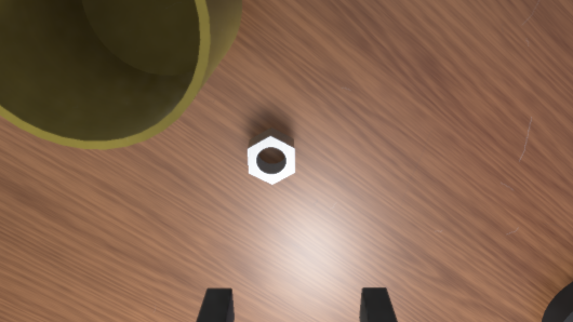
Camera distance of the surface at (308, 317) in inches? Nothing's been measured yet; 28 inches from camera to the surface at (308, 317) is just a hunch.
11.8 inches
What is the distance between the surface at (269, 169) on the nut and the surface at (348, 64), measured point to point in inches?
2.9 inches
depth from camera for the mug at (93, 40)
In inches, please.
8.1 inches
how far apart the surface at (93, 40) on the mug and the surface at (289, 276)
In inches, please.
7.3 inches
